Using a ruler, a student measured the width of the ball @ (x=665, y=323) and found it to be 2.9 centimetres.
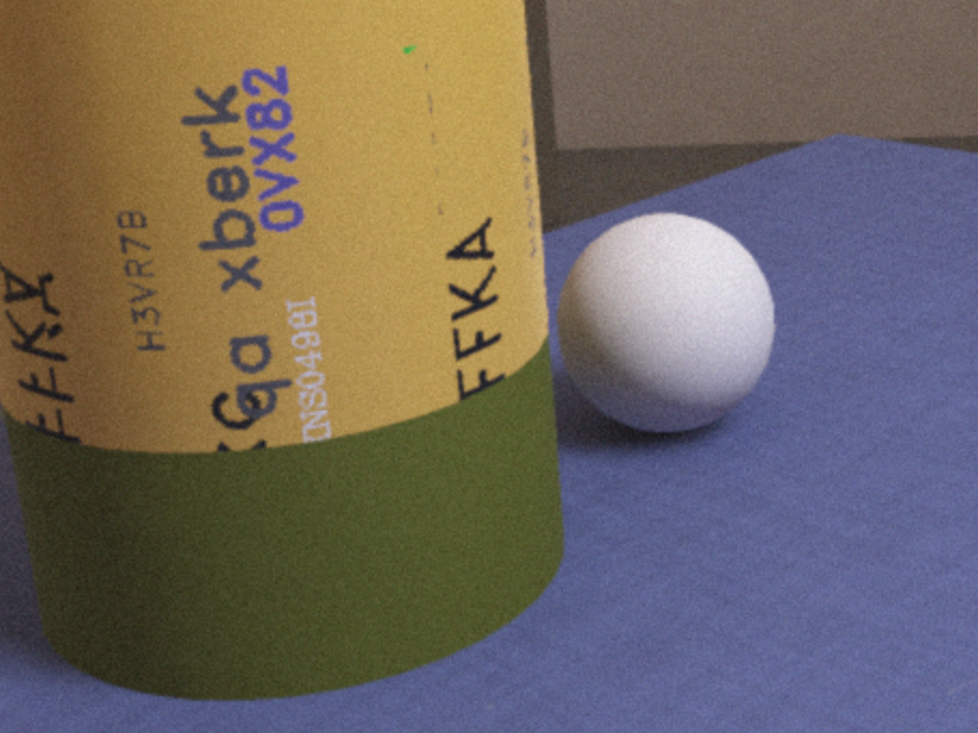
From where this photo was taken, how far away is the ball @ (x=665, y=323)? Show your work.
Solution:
Real size = 2.9 cm, as given
Opposite edges: (588, 399), (740, 247)
Size in the image = sqrt((740 - 588)^2 + (399 - 247)^2) = 215 px
Focal length: about 1740 px
Distance = focal length * real size / size in the image = 1740 * 2.9 / 215 = 23.5 cm
